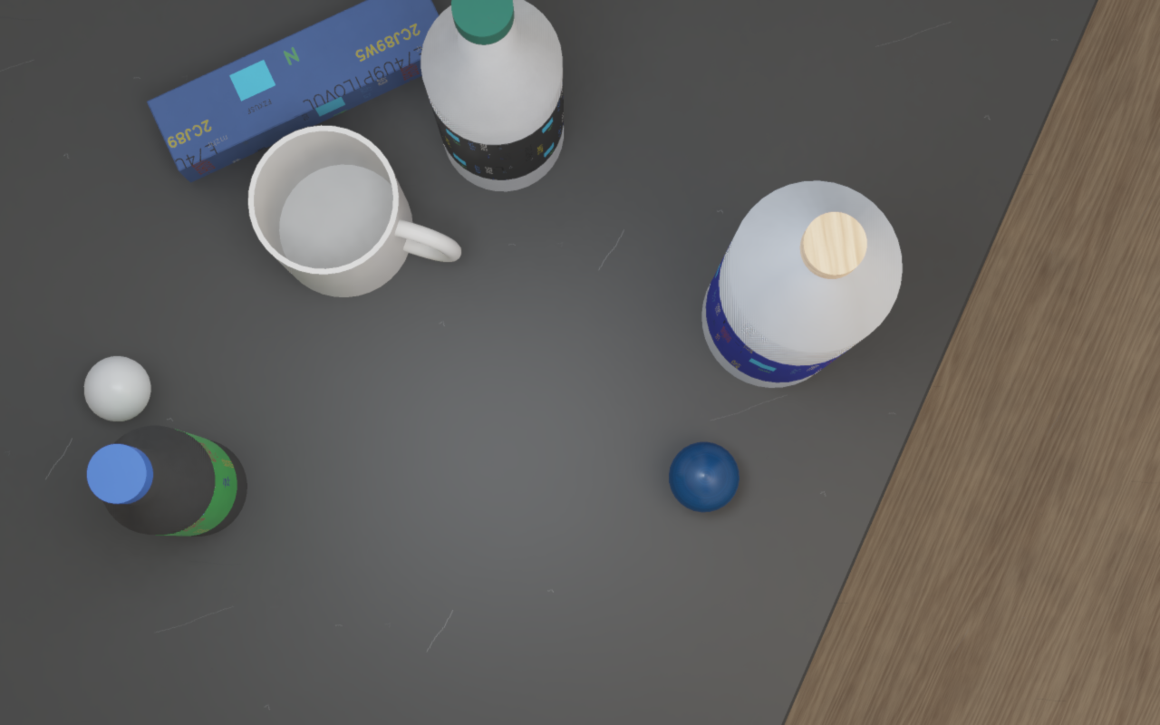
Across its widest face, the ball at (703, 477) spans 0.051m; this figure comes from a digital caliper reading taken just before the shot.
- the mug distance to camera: 1.581m
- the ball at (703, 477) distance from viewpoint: 1.517m
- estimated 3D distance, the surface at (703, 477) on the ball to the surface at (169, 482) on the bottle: 0.393m
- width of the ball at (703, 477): 0.051m
